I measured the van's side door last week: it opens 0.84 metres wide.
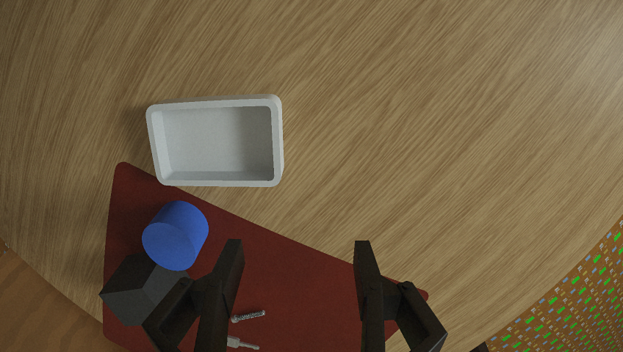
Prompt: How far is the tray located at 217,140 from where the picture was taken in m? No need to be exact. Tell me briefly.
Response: The camera is 0.24 metres from the tray located at 217,140.

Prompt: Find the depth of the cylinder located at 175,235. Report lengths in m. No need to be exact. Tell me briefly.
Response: Its depth is about 0.24 metres.

